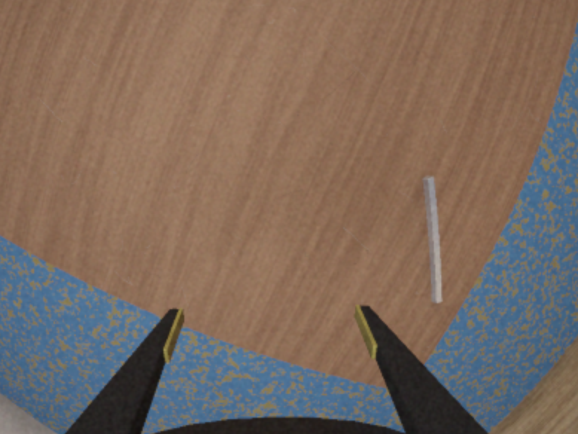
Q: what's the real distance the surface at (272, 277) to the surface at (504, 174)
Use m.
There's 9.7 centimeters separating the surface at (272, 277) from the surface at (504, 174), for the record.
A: 0.097
